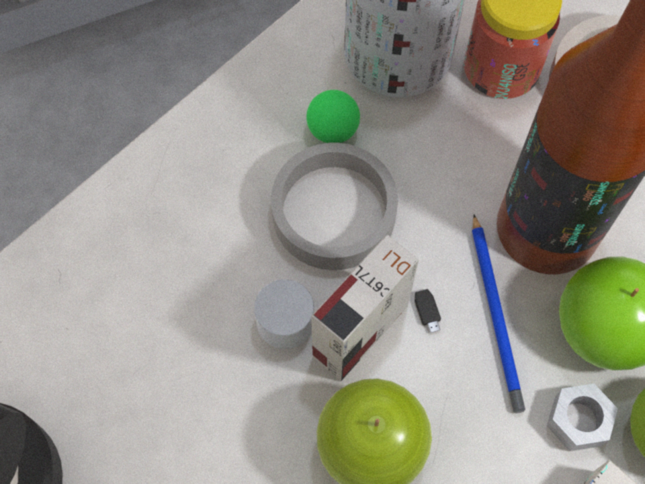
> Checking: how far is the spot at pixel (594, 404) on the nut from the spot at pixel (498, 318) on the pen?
87 mm
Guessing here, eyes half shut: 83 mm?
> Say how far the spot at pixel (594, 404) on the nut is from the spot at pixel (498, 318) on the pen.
87 mm
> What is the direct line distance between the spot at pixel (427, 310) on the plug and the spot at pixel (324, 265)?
80 mm
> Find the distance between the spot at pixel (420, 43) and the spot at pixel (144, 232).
242 mm
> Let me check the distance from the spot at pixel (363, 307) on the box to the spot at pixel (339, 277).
108 mm
